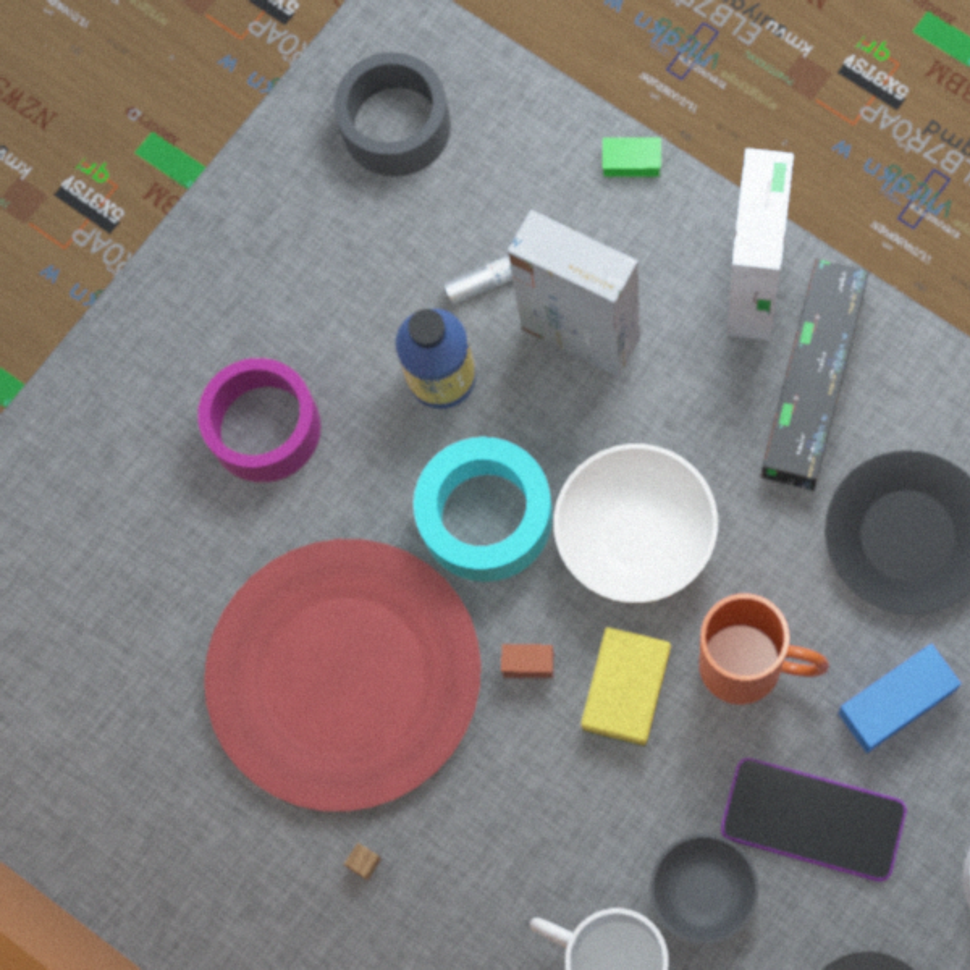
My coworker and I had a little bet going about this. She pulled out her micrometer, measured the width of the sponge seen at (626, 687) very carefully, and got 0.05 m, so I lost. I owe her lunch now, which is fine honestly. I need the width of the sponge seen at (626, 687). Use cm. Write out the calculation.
Actual span ≈ 5.0 cm, as given
Answer: 5.0 cm
